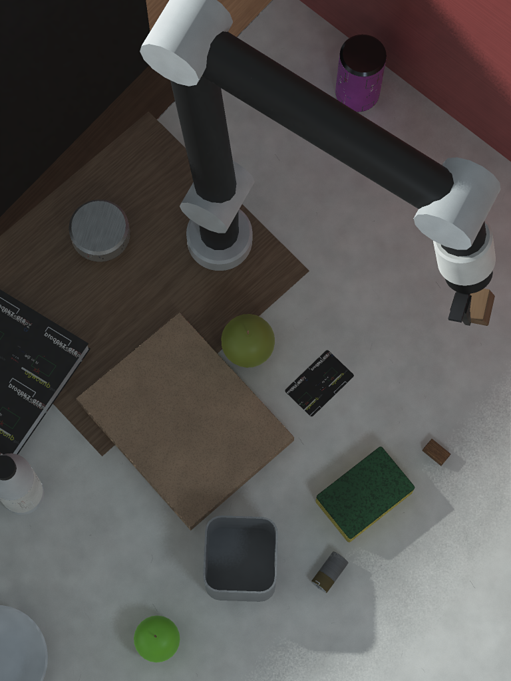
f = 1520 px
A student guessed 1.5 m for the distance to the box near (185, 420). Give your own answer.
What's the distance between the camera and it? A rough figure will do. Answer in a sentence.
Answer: The depth at the box near (185, 420) is 2.1 m.
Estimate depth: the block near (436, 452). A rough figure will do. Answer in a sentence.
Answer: Along the camera's viewing axis, the block near (436, 452) is 2.1 m out.
